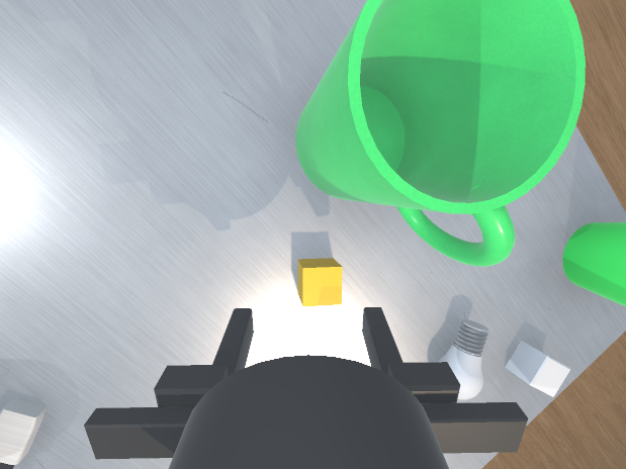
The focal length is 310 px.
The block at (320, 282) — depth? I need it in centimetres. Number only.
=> 16.7
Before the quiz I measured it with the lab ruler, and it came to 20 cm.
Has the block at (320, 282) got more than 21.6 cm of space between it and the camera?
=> Nope
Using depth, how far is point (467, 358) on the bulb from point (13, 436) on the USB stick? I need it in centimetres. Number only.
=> 30.6
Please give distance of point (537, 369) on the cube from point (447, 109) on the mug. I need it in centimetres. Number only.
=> 21.4
